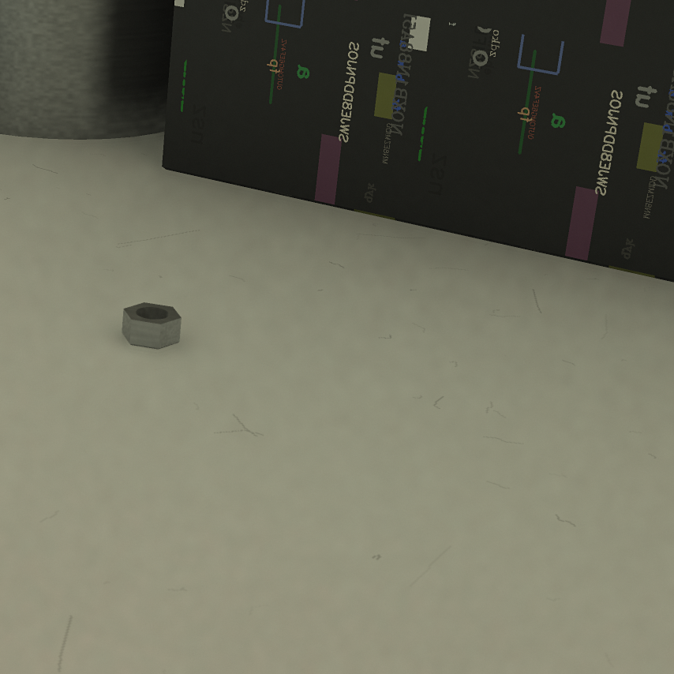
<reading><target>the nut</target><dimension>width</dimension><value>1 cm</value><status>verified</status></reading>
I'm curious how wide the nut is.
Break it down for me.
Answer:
Actual size = 1.0 cm (given)
There's nothing to calculate: the width is 1.0 cm.
